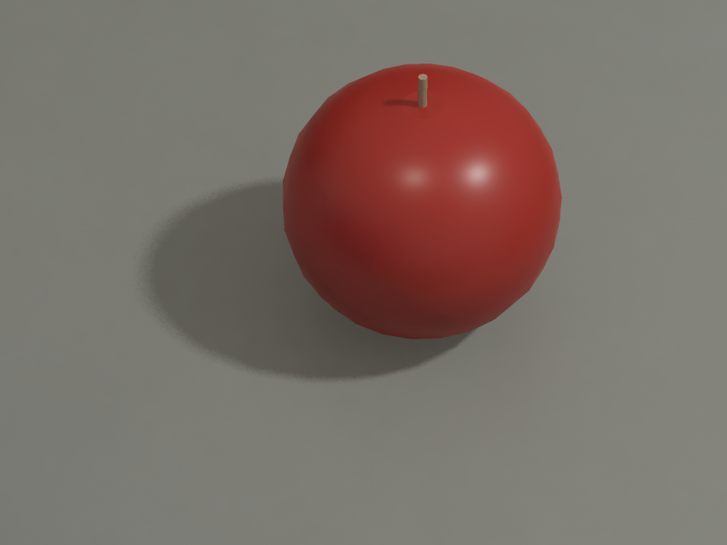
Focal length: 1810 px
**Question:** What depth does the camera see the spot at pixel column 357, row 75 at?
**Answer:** approximately 62.9 centimeters

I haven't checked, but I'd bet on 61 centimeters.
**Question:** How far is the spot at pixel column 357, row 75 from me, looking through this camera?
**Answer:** approximately 62.9 centimeters

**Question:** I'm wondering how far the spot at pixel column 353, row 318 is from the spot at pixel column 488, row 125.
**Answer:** approximately 6.9 centimeters

